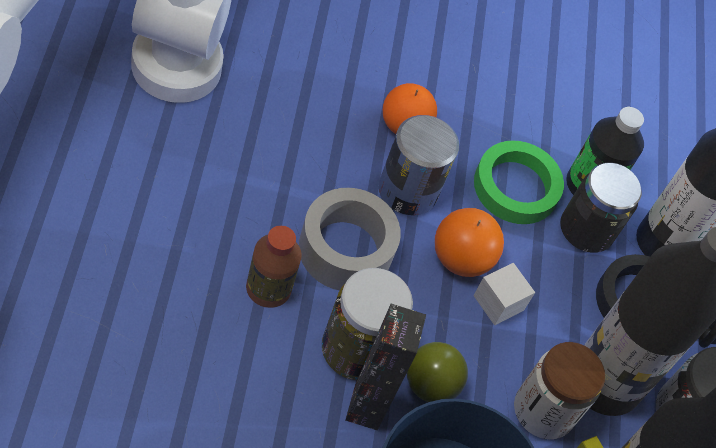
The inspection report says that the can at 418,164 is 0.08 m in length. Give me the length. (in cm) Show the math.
True span ≈ 8.0 cm, as given
No estimate is needed, so the answer is 8.0 cm.
